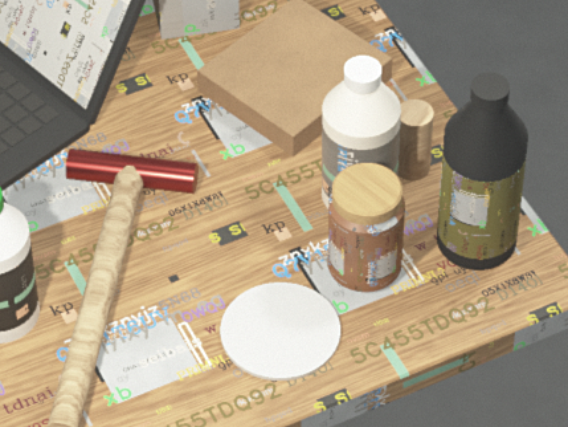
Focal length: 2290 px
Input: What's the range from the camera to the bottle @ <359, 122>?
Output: Depth: 184 cm.
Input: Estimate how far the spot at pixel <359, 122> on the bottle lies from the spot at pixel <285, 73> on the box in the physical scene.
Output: ~18 cm
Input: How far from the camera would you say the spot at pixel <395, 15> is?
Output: Depth: 340 cm.
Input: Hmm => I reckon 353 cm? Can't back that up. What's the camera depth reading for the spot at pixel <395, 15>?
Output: The spot at pixel <395, 15> sits about 340 cm away.
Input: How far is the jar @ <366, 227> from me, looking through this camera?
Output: 181 cm.
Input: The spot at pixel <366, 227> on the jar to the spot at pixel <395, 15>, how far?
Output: Roughly 162 cm.
